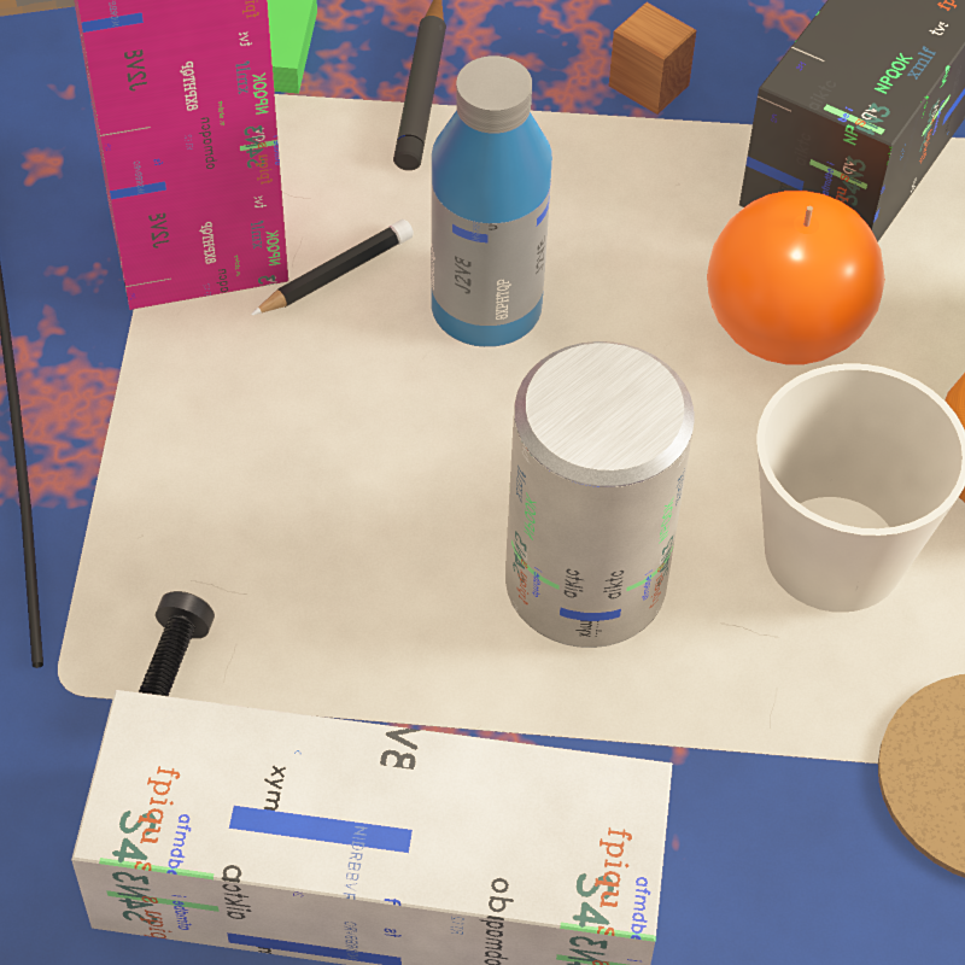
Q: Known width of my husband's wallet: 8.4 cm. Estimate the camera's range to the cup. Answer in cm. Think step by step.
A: Physical span ≈ 7.9 cm
Endpoints: (760, 422), (927, 539)
Span in the image = √((927 - 760)² + (539 - 422)²) = 204 px
Focal length ≈ 2270 px
Depth = focal length × physical span / span in the image = 2270 × 7.9 / 204 = 87.9 cm
